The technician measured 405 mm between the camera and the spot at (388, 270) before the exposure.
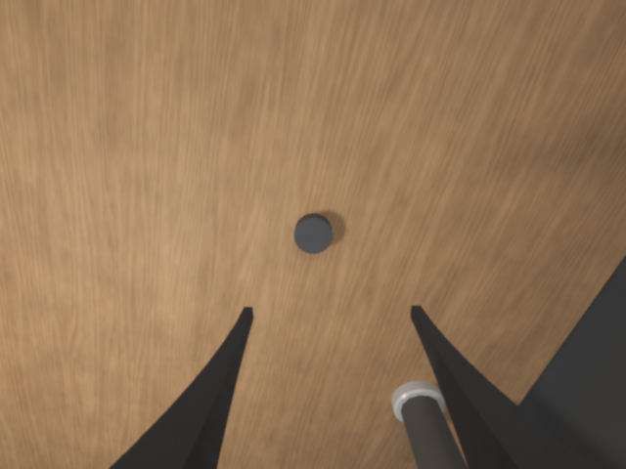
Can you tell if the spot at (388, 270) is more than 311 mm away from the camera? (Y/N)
Y
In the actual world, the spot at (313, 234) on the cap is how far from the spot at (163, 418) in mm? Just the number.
280
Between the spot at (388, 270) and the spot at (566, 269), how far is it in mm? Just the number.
264
